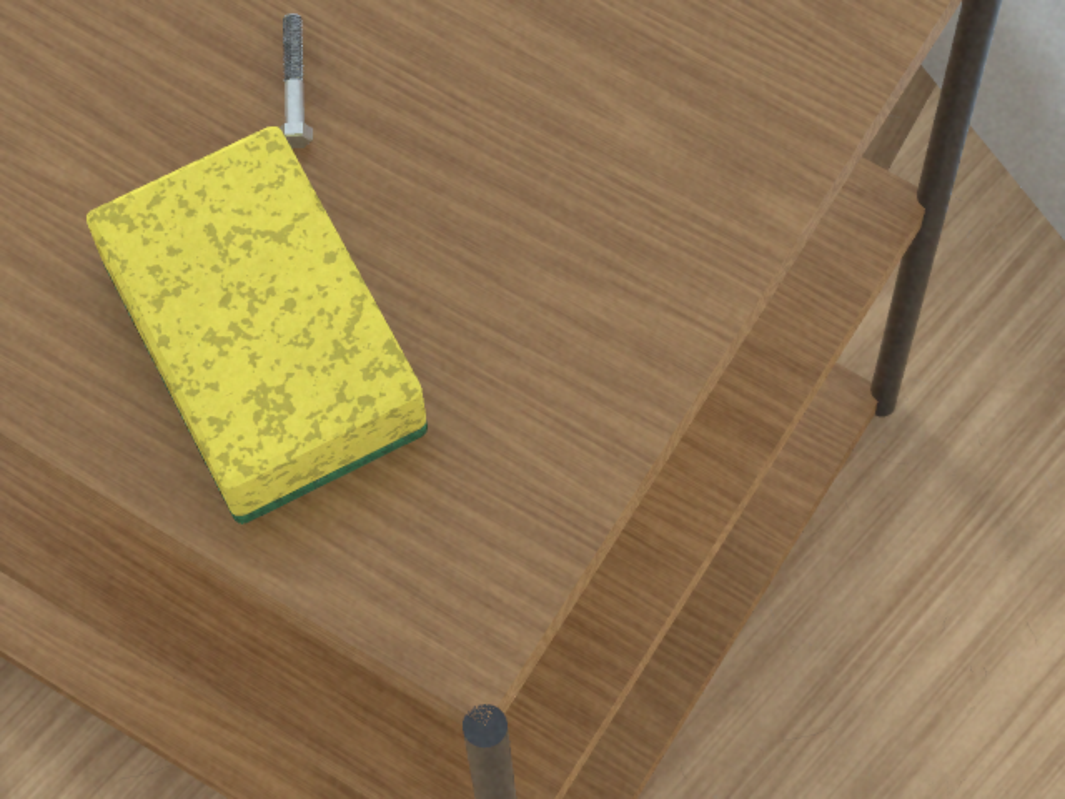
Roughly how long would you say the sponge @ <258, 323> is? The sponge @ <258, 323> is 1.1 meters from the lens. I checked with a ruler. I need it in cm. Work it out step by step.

Depth ≈ 110.0 cm (given)
Edge pixels: (181, 168), (339, 476)
Apparent size = √((339 - 181)² + (476 - 168)²) = 346 px
Focal length ≈ 2900 px
Actual size = depth · apparent size / focal length = 110.0 · 346 / 2900 = 13.1 cm
